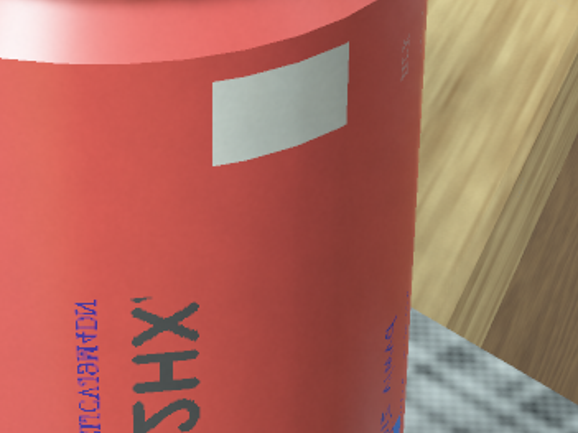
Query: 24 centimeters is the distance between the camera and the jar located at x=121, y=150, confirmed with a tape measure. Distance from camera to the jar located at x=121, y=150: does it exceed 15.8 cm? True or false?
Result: true
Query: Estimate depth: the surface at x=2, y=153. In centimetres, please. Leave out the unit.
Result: 24.2
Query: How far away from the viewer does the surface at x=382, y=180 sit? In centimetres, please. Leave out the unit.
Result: 26.4
